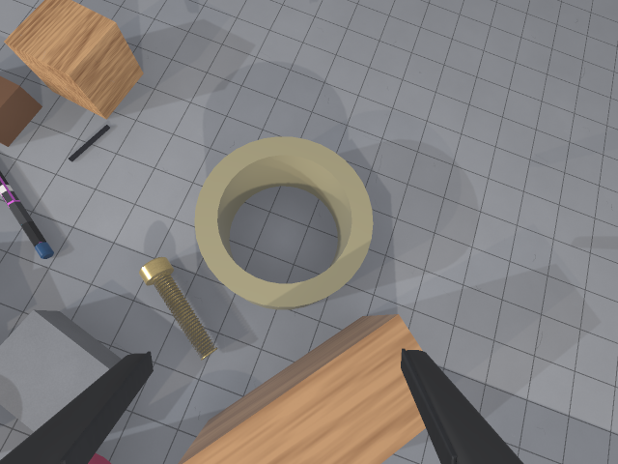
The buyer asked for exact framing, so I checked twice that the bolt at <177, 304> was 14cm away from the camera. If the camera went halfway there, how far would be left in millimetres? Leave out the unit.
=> 70
